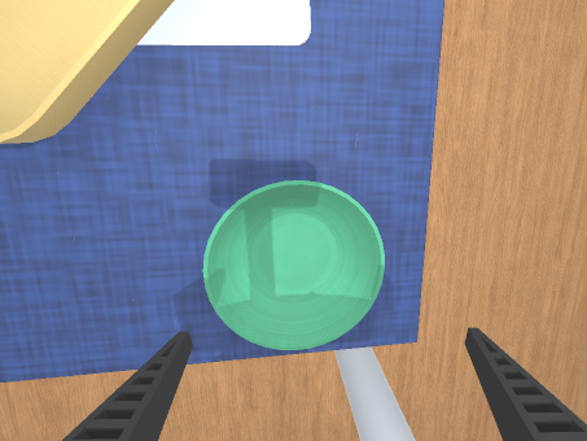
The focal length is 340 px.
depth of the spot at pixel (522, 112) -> 114.2 cm.
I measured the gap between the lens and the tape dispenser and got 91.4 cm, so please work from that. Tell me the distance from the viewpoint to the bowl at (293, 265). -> 29.5 cm.
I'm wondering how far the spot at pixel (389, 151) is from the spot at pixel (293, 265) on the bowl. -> 12.7 cm.
